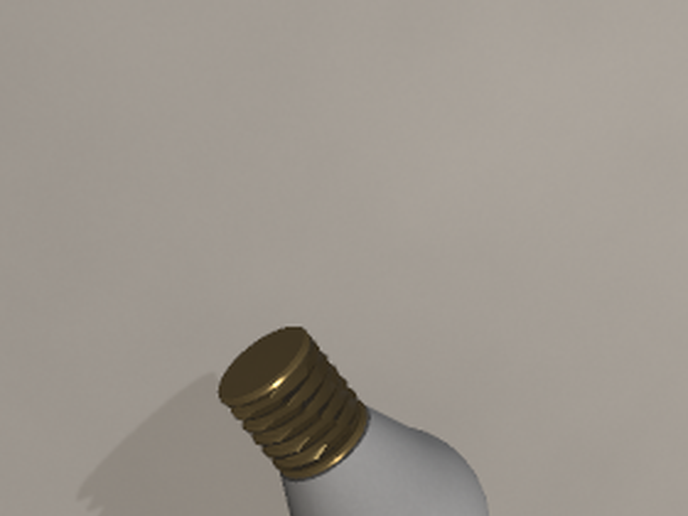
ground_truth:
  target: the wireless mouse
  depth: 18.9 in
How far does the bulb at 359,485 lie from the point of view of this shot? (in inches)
5.6 in

